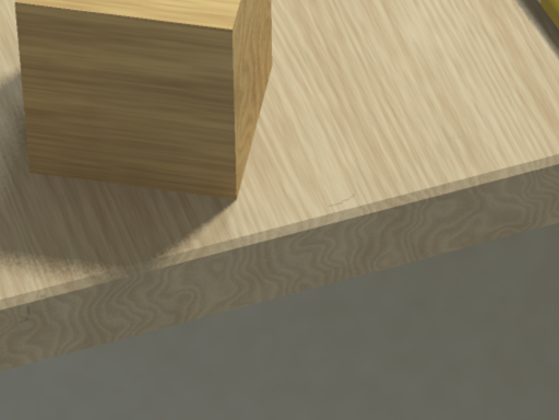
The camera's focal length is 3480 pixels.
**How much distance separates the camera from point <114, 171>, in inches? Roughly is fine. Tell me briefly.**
The range from the camera to point <114, 171> is 39 in.

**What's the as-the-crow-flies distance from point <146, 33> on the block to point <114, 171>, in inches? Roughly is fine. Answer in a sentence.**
The Euclidean distance from point <146, 33> on the block to point <114, 171> measures 2 in.

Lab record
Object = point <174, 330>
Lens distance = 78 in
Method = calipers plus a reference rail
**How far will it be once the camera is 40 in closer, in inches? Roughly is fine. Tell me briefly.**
It works out to 38 in.

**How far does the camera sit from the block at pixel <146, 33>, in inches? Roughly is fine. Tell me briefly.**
The block at pixel <146, 33> sits 38 in from the camera.

